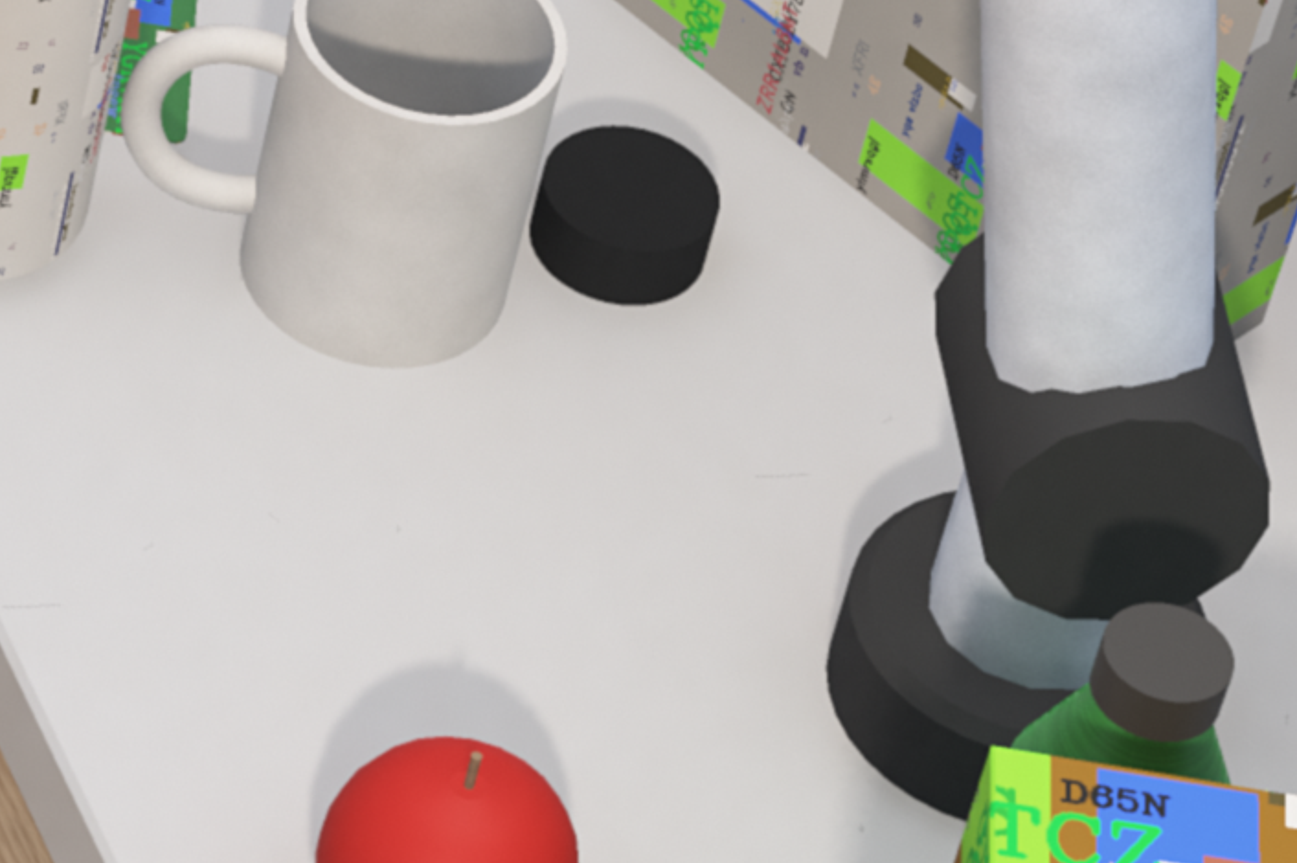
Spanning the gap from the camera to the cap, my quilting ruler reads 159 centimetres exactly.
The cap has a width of 3 centimetres.
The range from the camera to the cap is 159 centimetres.
